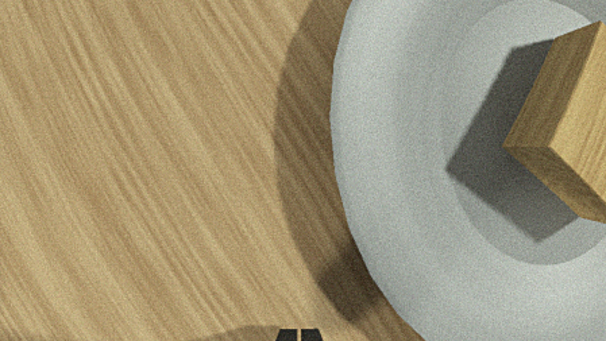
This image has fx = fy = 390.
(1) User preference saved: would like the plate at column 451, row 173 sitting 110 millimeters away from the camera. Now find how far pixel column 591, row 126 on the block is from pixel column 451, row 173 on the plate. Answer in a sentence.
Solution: As the crow flies, pixel column 451, row 173 on the plate to pixel column 591, row 126 on the block is 57 millimeters.
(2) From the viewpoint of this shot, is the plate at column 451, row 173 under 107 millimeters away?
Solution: No.
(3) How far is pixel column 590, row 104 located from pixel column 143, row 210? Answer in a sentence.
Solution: The distance from pixel column 590, row 104 to pixel column 143, row 210 is 168 millimeters.
